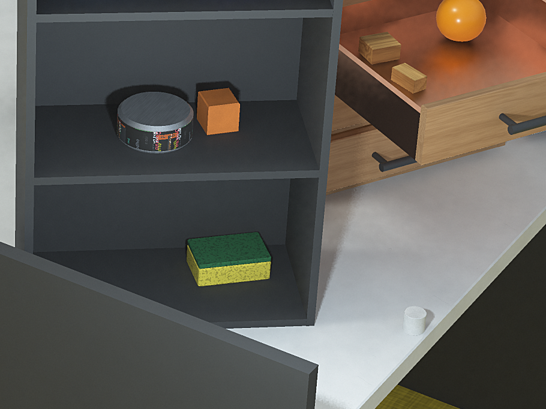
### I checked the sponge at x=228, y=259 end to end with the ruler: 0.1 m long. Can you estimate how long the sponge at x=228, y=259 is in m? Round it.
0.1 m

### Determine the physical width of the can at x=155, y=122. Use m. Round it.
0.1 m

